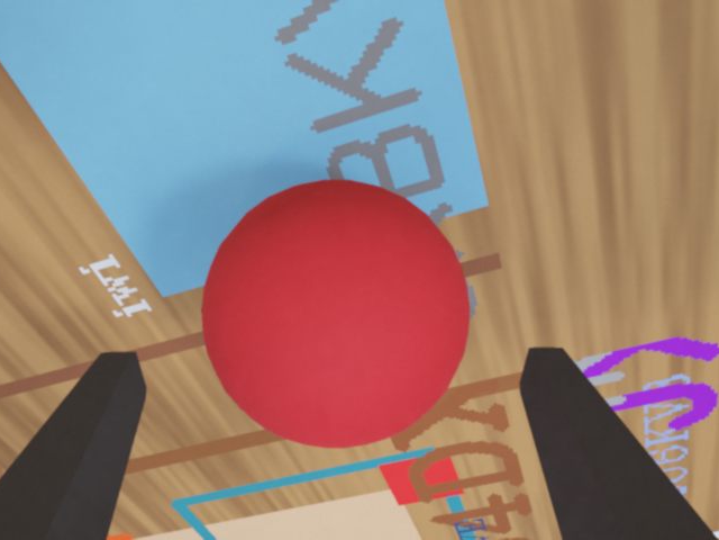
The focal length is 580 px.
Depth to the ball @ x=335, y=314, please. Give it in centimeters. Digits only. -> 6.8
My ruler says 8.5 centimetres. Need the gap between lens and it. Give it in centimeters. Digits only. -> 8.5
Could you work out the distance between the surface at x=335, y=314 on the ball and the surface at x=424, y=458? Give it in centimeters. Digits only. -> 11.1
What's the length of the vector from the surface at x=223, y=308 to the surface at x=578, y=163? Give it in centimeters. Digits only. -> 7.8
